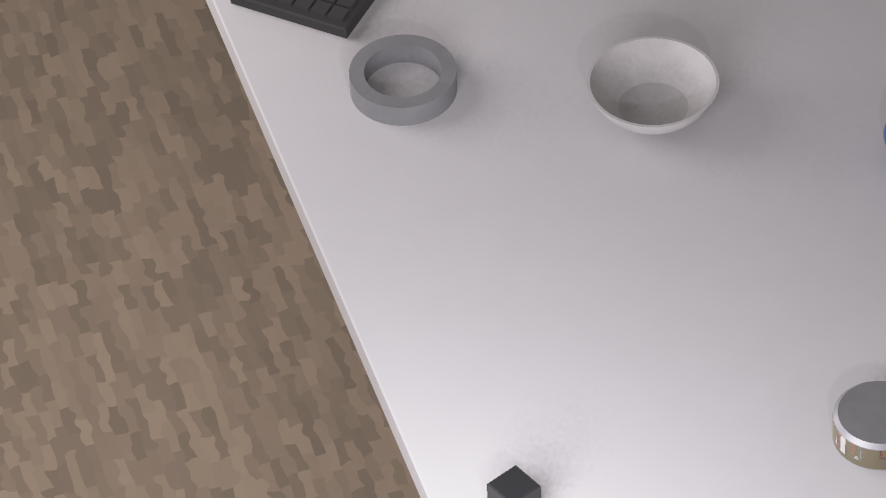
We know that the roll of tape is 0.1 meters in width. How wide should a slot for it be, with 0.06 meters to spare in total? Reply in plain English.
That comes to 0.16 meters.
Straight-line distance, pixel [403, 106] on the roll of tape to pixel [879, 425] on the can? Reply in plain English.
It comes to 0.59 meters.
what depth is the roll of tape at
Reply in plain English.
That's 4.2 meters.
